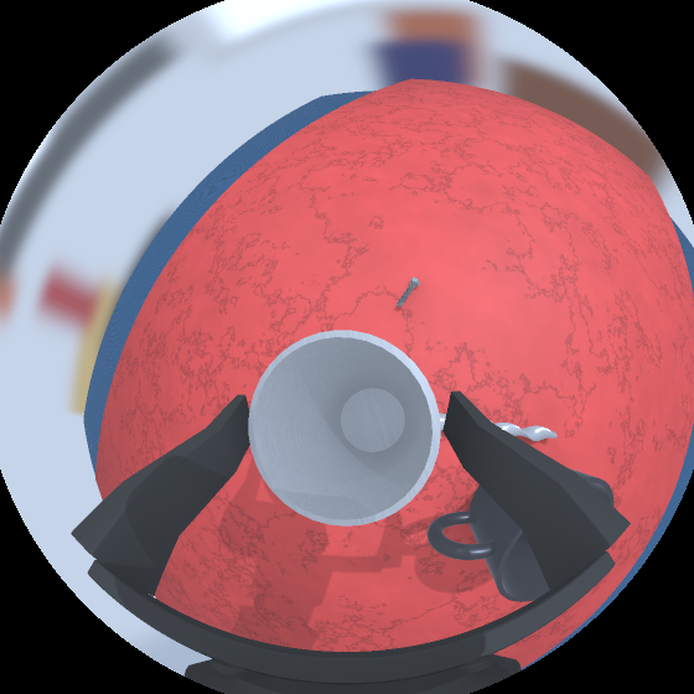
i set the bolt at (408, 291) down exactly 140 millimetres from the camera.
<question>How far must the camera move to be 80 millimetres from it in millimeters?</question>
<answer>60 millimetres</answer>
